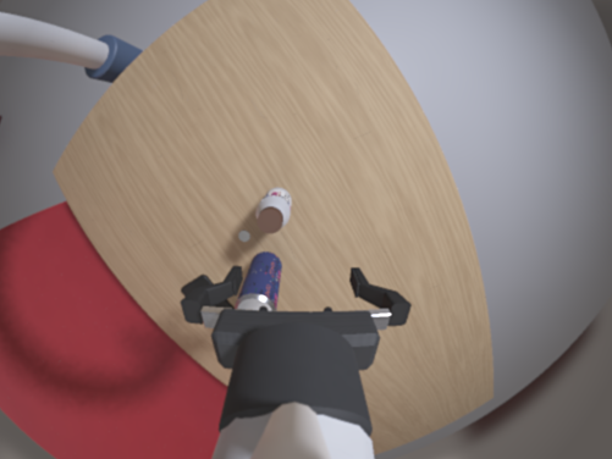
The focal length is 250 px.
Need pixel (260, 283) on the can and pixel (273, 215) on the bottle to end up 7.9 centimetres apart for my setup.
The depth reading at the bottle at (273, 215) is 28.1 centimetres.
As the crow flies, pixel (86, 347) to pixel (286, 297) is 53.2 centimetres.
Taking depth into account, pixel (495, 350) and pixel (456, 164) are 204.6 centimetres apart.
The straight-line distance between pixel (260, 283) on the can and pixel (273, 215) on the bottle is 9.4 centimetres.
